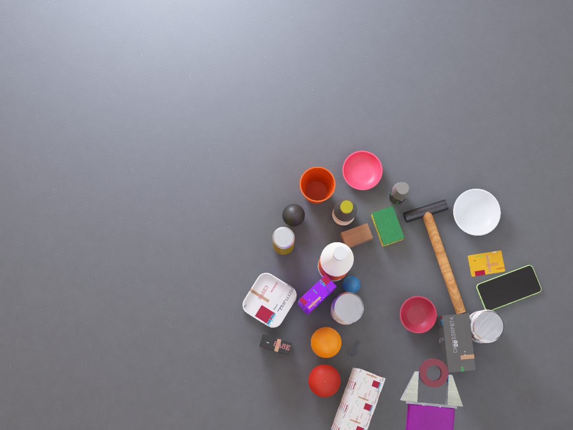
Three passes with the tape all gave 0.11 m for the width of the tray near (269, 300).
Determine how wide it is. 0.11 m
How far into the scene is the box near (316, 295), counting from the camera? 2.16 m
